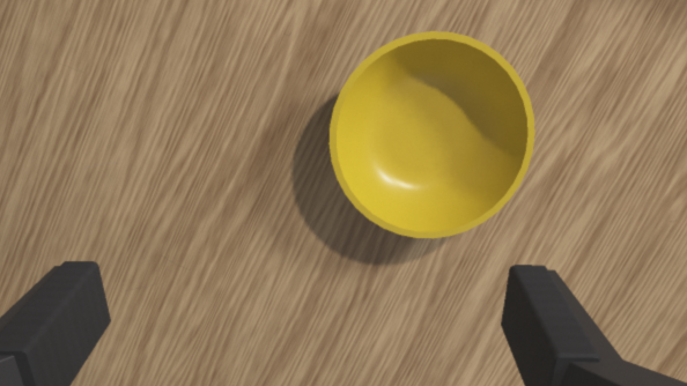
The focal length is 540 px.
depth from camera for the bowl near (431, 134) 256 millimeters
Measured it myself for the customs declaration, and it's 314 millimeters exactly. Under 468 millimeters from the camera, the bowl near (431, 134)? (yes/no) yes
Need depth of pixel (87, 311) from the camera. 138 millimeters
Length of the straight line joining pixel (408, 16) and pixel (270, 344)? 215 millimeters
